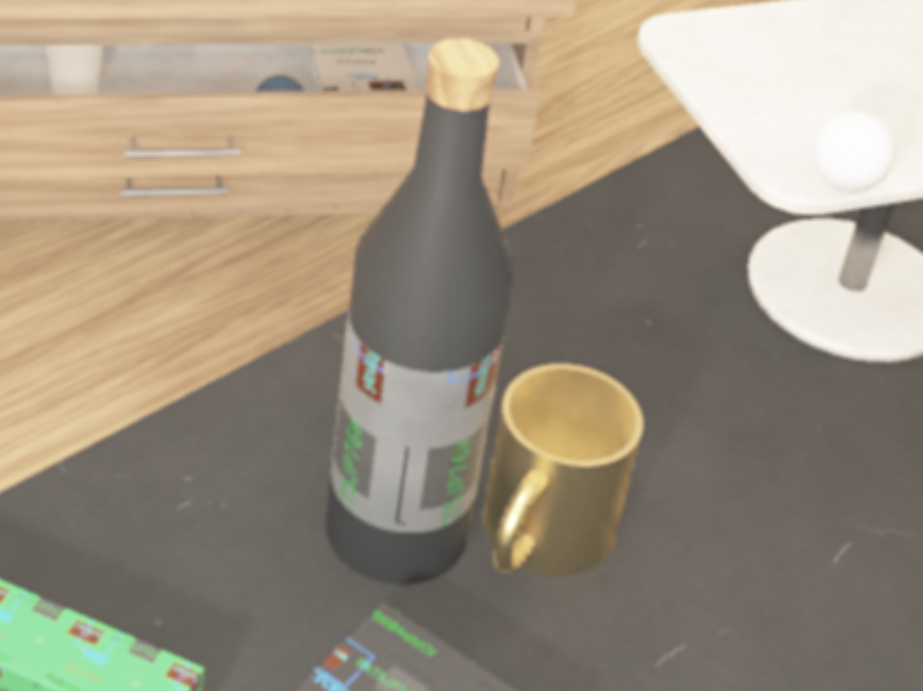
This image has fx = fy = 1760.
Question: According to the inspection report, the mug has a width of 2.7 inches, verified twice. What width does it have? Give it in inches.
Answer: 2.7

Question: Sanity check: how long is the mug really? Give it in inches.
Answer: 4.3

